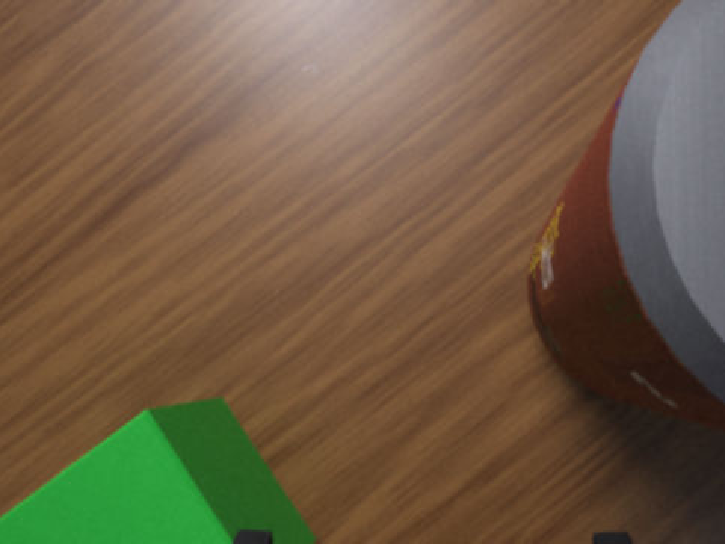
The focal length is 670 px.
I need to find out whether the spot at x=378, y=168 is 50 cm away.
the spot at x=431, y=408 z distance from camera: 19.4 cm
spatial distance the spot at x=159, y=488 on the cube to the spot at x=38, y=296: 9.4 cm
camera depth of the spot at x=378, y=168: 20.6 cm
